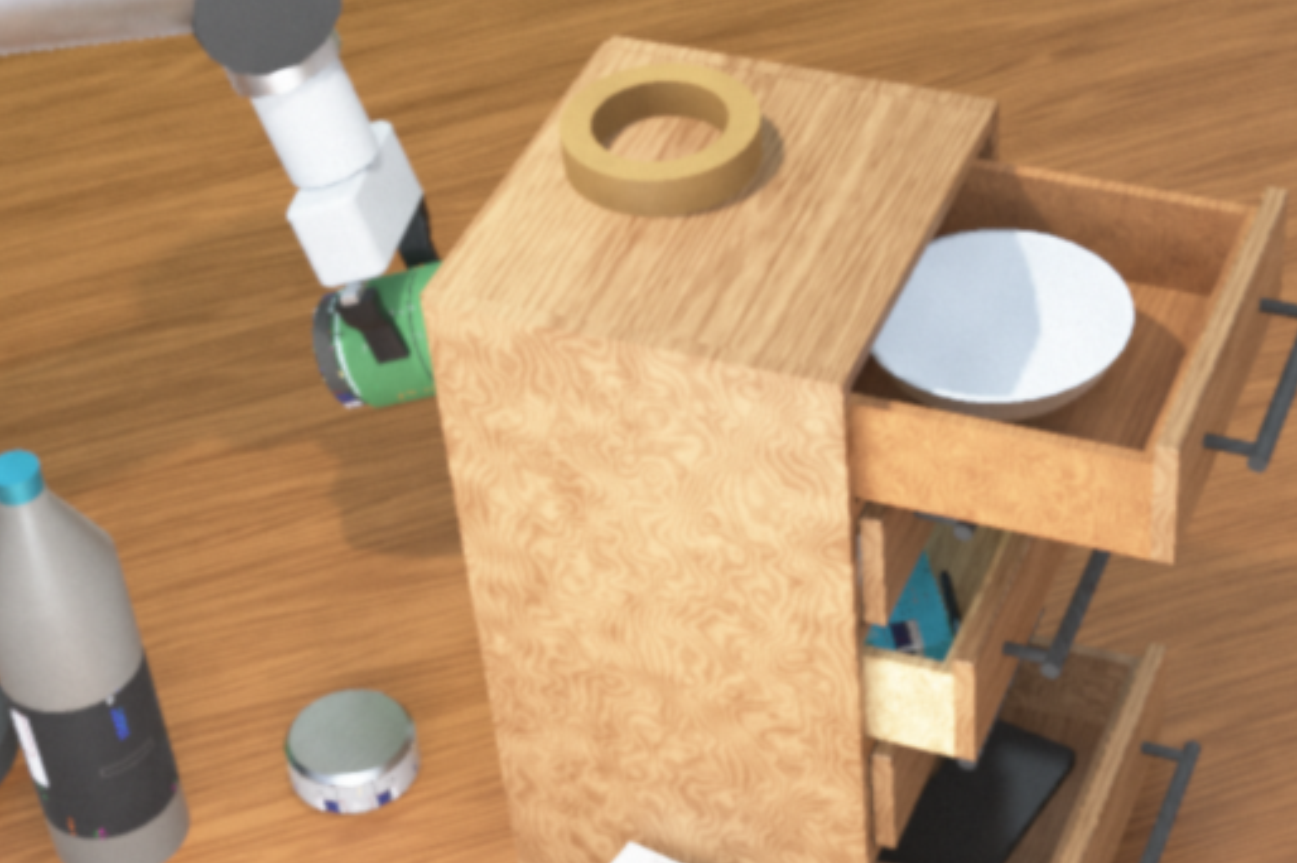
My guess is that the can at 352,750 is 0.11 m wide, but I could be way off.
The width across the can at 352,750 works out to 0.08 m.
